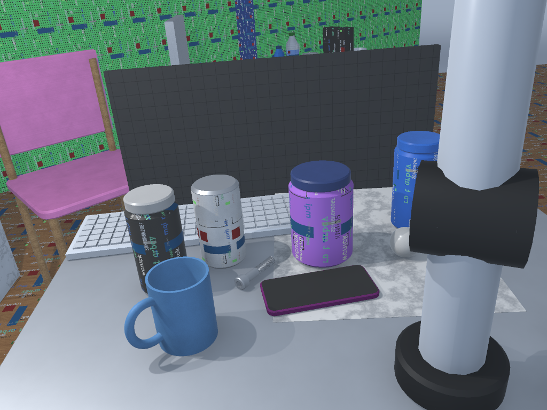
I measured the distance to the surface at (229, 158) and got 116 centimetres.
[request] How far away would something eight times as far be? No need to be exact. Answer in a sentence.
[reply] Going by the figure you gave, it's 928 centimetres.
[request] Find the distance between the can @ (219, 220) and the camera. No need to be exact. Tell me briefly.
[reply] 62 centimetres from the camera.
